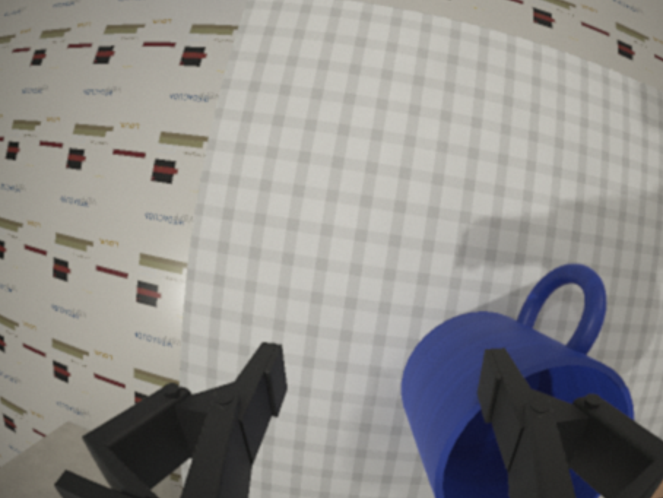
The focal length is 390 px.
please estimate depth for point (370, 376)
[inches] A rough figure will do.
Around 8 in.

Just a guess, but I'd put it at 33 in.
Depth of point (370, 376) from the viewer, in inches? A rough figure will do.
Around 8 in.

